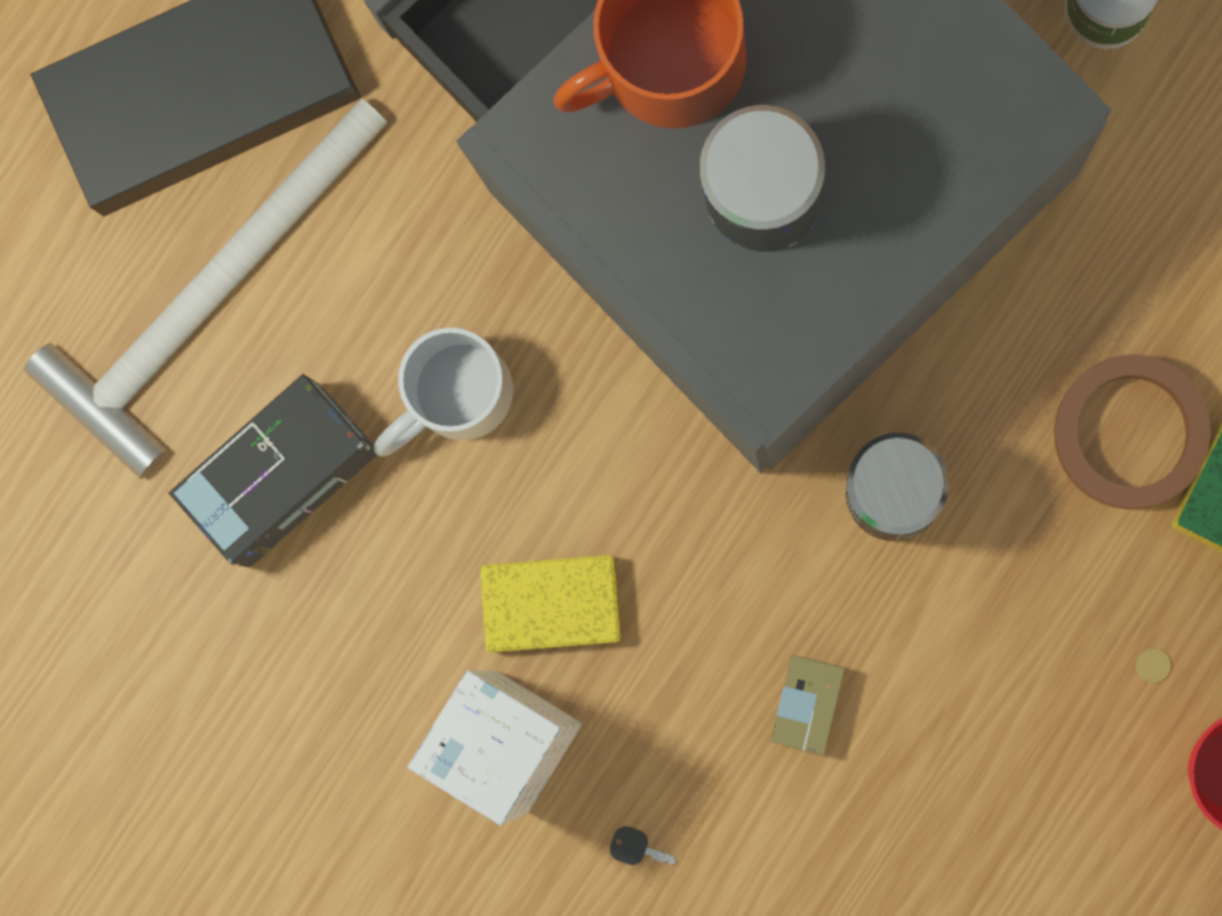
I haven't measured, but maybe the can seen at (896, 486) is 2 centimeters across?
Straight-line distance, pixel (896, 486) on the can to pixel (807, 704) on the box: 18 centimeters.
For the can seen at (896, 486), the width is 7 centimeters.
